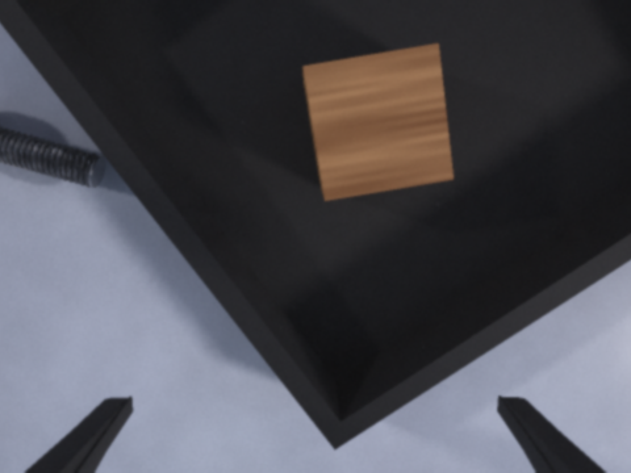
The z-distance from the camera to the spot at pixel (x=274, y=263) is 18.6 cm.
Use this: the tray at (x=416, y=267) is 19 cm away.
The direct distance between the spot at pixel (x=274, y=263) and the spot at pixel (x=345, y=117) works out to 6.8 cm.
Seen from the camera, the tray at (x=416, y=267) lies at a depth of 19 cm.
